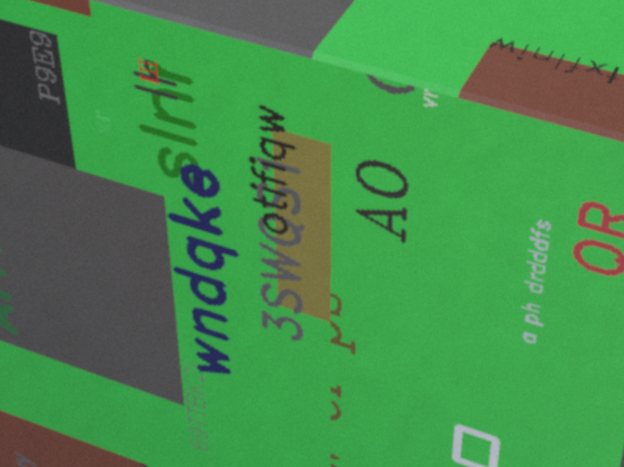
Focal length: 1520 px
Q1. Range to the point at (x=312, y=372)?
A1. 25.7 centimetres

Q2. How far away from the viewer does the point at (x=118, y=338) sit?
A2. 27.5 centimetres

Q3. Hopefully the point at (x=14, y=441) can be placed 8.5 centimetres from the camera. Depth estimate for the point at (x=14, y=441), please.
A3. 31.2 centimetres

